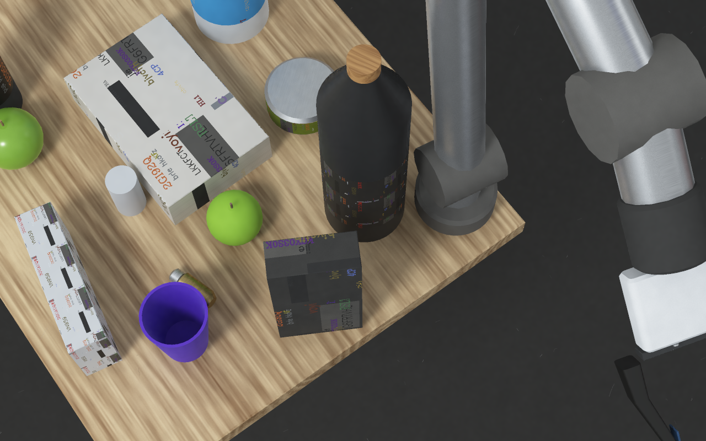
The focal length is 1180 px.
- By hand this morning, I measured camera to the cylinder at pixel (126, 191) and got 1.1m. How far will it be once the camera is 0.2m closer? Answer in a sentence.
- It works out to 0.9m.
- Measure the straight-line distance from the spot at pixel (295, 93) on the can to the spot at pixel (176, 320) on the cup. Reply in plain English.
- Straight-line distance, the spot at pixel (295, 93) on the can to the spot at pixel (176, 320) on the cup: 0.251m.
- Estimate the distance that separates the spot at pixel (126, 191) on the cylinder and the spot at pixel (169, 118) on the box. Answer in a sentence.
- Measured point to point, the spot at pixel (126, 191) on the cylinder and the spot at pixel (169, 118) on the box are 0.088m apart.
